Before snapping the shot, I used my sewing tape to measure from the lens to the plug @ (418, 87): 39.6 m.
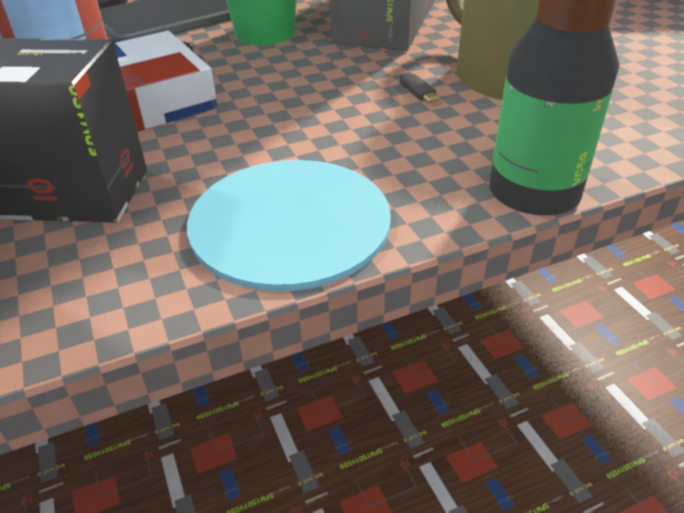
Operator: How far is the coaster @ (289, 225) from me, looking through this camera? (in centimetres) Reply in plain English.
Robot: Somewhere near 29.5 cm.
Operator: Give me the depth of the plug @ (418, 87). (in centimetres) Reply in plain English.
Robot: That 39.6 m doesn't fit this picture. I'd estimate 39.6 cm.
